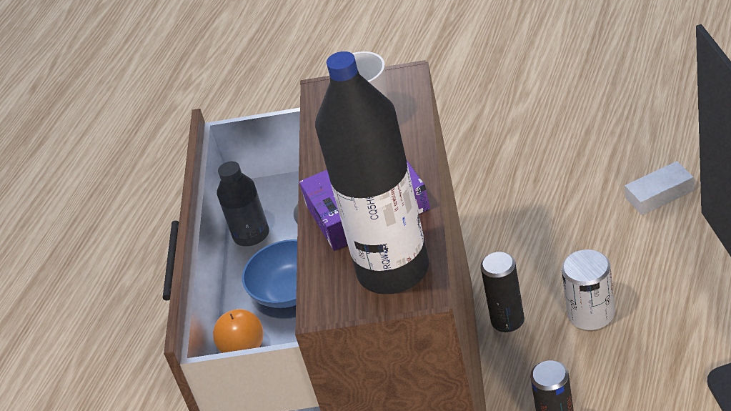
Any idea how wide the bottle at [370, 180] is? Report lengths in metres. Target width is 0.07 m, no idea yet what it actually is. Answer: around 0.08 m
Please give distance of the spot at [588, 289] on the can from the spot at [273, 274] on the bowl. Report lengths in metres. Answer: around 0.49 m
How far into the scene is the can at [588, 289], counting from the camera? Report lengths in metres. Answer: around 2.01 m
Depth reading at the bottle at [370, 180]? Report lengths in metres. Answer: around 1.45 m
